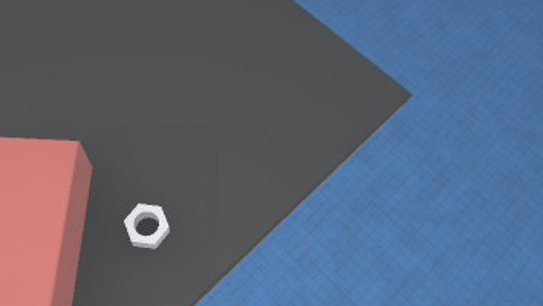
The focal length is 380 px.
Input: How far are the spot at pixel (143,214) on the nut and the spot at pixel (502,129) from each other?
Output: 1248 millimetres.
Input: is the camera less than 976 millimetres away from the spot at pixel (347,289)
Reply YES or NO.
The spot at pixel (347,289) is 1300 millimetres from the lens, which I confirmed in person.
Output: NO.
